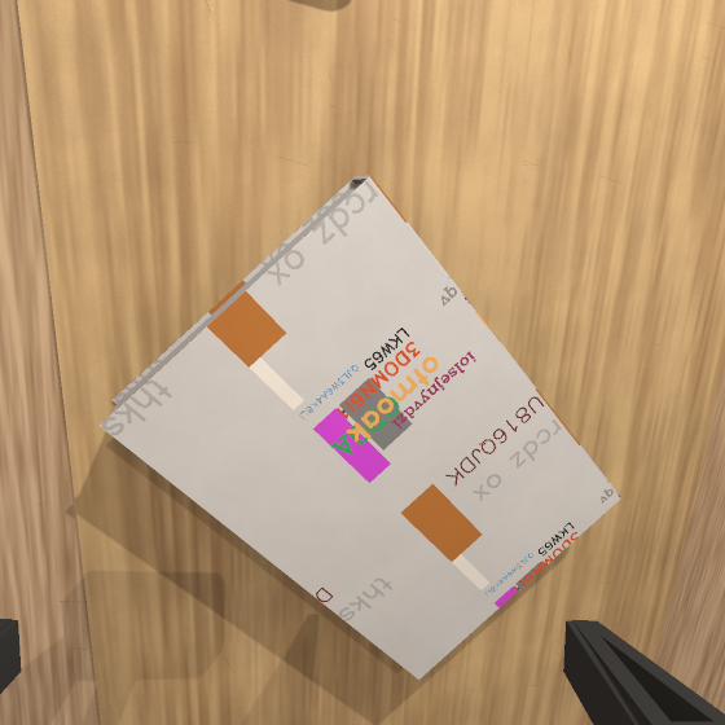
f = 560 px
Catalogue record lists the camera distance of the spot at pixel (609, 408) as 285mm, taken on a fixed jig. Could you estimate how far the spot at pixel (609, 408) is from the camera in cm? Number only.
28.5
